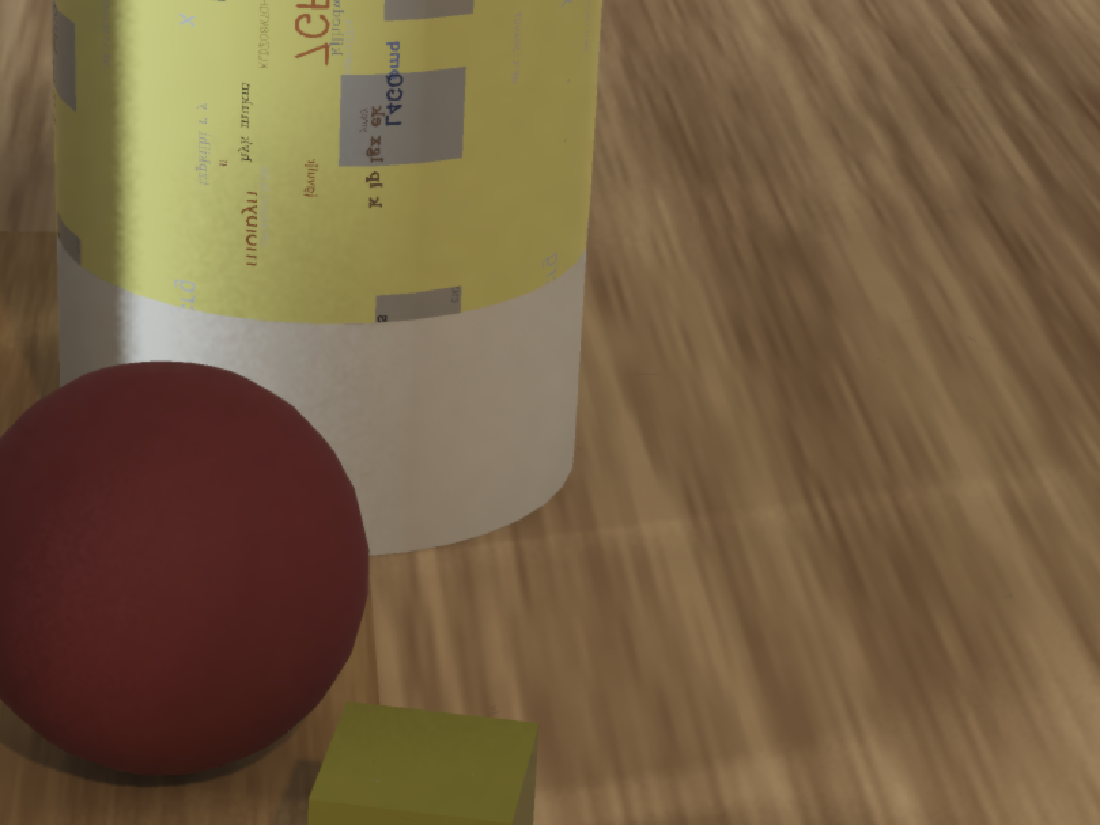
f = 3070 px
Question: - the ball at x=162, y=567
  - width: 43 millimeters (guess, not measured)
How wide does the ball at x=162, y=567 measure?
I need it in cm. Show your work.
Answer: Depth ≈ 41.0 cm
Edges: (15, 421), (308, 713)
Apparent size = √((308 - 15)² + (713 - 421)²) = 414 px
Actual size = depth × apparent size / focal length = 41.0 × 414 / 3070 = 5.5 cm
